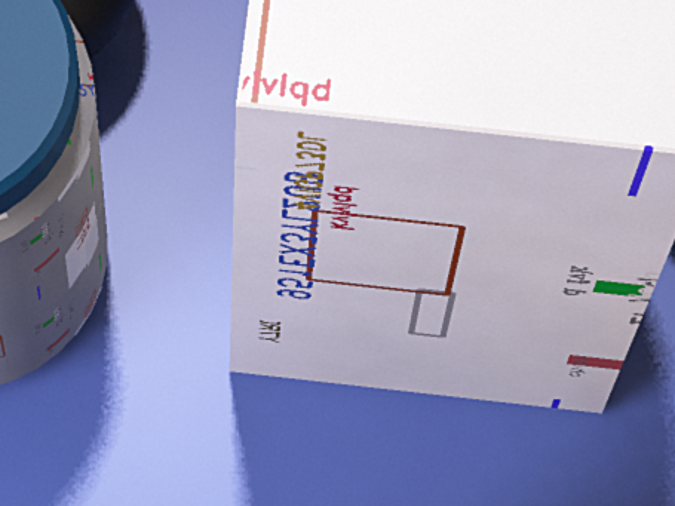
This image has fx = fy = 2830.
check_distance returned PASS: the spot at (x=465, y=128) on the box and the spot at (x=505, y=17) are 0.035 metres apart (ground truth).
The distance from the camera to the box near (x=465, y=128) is 0.765 metres.
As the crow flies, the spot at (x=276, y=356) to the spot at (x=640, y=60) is 0.22 metres.
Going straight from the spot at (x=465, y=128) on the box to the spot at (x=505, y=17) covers 0.035 metres.
